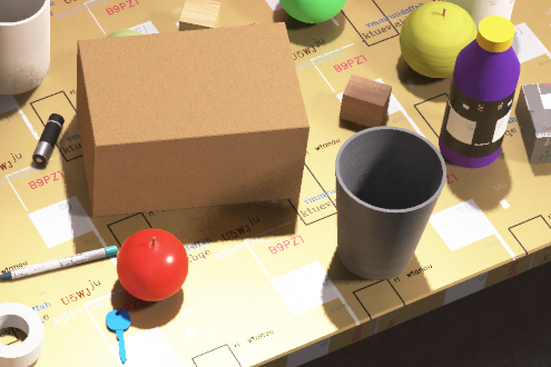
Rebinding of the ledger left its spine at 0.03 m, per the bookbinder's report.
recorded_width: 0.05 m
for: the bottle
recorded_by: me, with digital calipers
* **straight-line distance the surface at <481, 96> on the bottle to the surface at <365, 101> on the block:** 0.11 m
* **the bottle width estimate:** 0.05 m
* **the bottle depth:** 1.81 m
